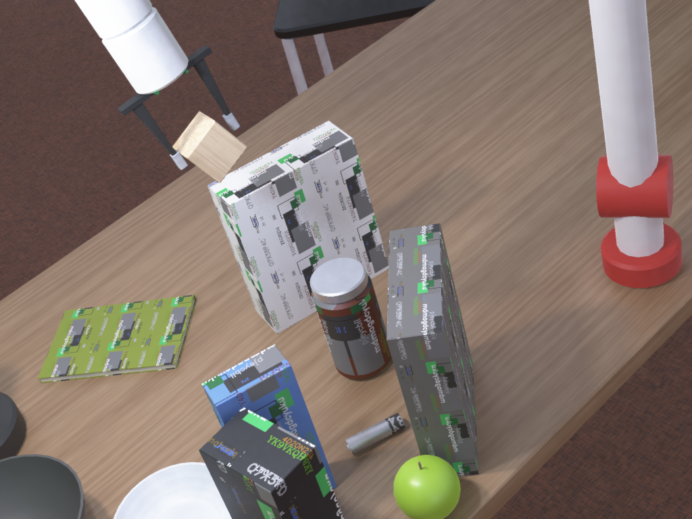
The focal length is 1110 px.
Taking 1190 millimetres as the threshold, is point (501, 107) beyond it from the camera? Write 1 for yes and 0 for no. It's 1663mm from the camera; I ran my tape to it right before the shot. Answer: 1.
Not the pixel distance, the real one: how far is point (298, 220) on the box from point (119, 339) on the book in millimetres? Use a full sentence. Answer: The vector from point (298, 220) on the box to point (119, 339) on the book has a length of 304 millimetres.
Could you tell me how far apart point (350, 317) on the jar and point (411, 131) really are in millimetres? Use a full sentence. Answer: The Euclidean distance from point (350, 317) on the jar to point (411, 131) measures 520 millimetres.
